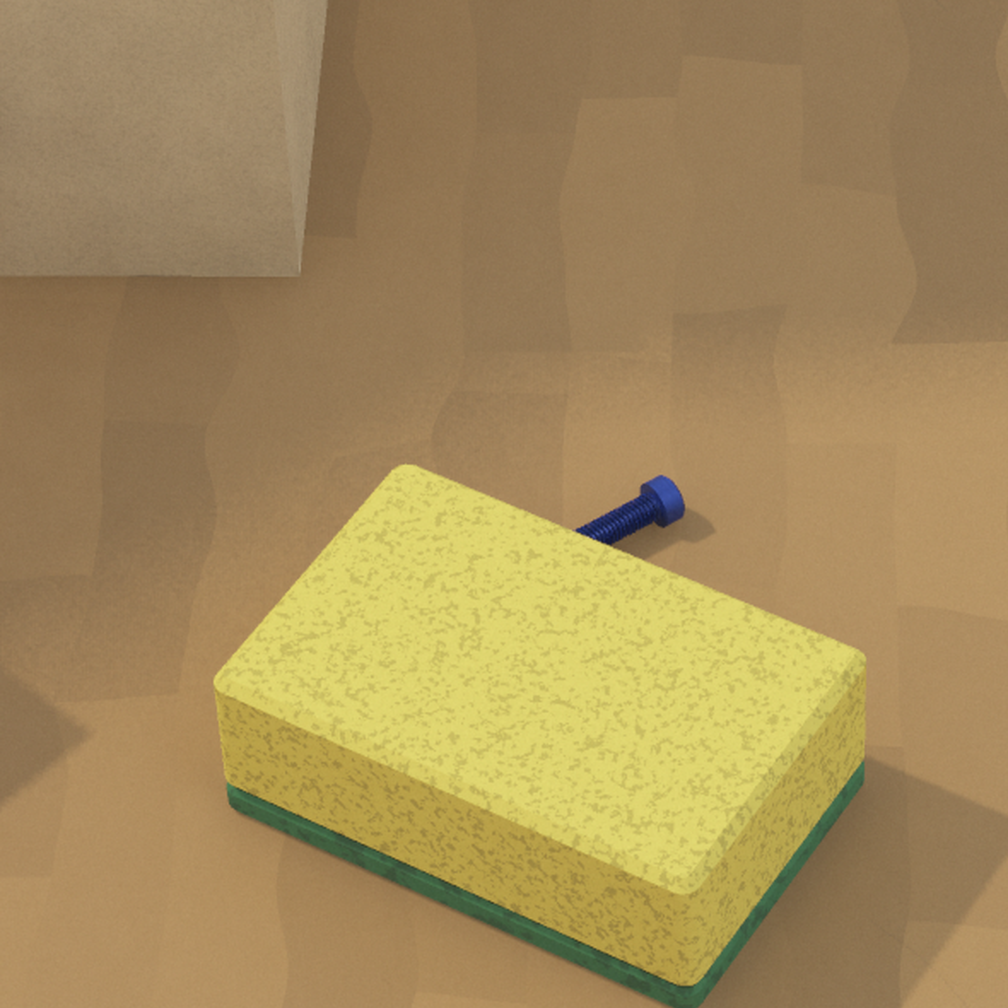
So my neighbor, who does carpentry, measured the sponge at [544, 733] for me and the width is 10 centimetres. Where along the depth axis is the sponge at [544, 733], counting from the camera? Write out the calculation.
True size ≈ 10.0 cm (as stated)
Edges: (457, 910), (619, 550)
Apparent size = √((619 - 457)² + (910 - 550)²) = 395 px
Focal length ≈ 5160 px
Distance from the camera = focal length × true size / apparent size = 5160 × 10.0 / 395 = 130.6 cm
